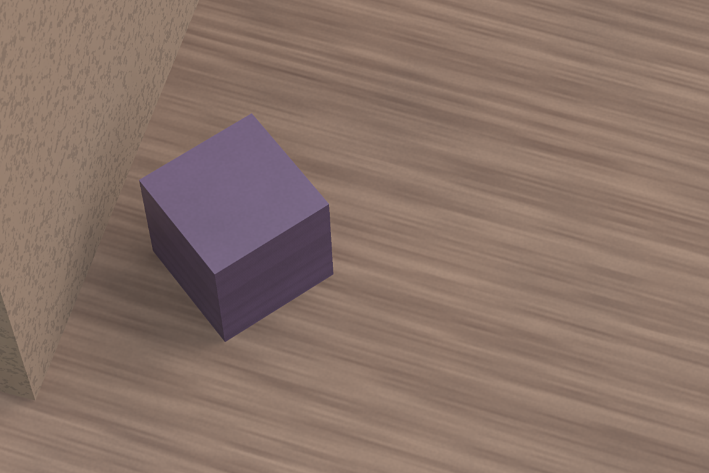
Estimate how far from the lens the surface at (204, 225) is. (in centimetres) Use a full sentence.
Seen from the camera, the surface at (204, 225) lies at a depth of 48.4 centimeters.

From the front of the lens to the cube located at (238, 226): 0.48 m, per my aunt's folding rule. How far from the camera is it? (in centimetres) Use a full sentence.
The camera is separated from the cube located at (238, 226) by 48 centimeters.

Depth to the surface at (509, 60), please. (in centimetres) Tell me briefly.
The depth at the surface at (509, 60) is 54 centimeters.

